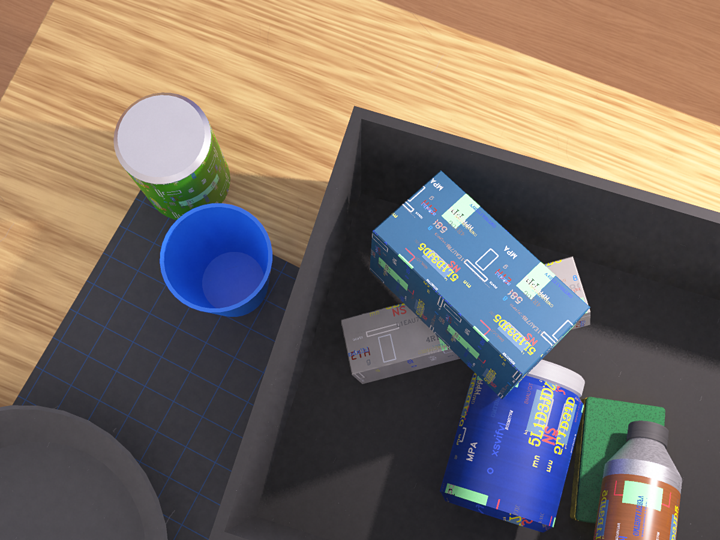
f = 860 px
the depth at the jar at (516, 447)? 24.5 in.
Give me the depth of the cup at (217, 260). 29.2 in.
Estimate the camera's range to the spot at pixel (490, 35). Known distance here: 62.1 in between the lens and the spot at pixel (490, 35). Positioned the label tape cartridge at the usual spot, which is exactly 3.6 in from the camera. 62.1 in.
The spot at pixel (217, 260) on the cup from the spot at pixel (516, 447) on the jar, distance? 11.7 in.
